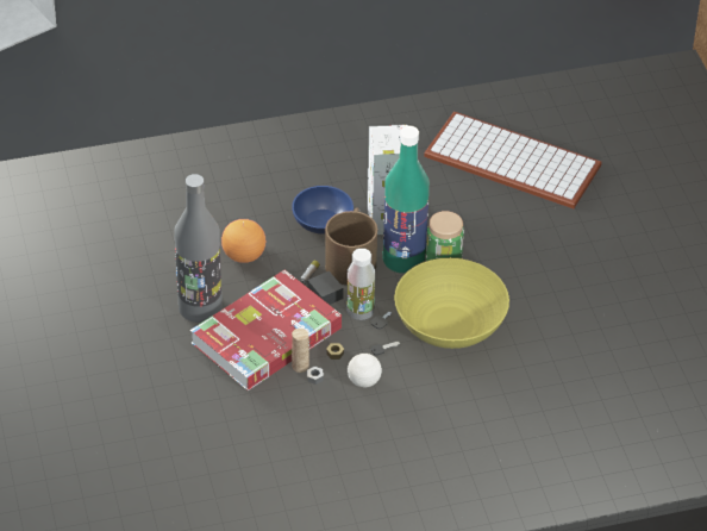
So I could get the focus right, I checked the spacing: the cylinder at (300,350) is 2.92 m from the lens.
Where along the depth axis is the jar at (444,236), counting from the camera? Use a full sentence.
Relative to the camera, the jar at (444,236) sits at a depth of 3.02 m.
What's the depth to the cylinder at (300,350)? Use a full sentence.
The z-distance from the camera to the cylinder at (300,350) is 2.92 m.
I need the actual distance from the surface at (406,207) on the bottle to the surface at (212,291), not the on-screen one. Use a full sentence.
Taking depth into account, the surface at (406,207) on the bottle and the surface at (212,291) are 0.27 m apart.
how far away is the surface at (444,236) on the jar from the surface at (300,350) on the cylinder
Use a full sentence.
The Euclidean distance from the surface at (300,350) on the cylinder to the surface at (444,236) on the jar measures 0.25 m.
